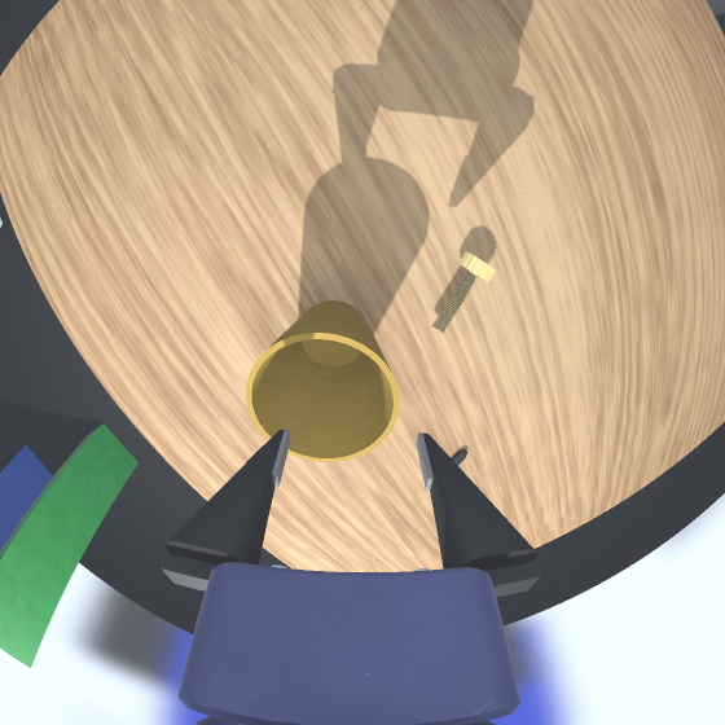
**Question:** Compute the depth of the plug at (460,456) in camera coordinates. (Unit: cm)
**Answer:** Around 28 cm

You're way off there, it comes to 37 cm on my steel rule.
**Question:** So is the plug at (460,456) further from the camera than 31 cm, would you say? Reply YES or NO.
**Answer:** YES

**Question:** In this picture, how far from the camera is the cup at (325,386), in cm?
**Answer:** Around 29 cm

